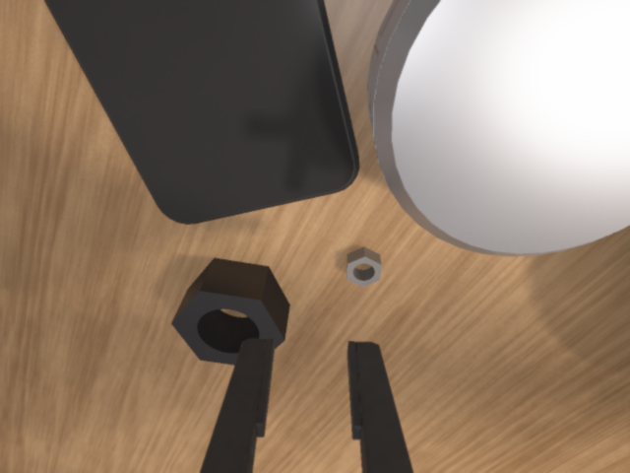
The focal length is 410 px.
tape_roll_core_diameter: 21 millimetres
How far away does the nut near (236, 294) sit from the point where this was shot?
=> 148 millimetres
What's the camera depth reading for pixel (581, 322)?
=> 173 millimetres
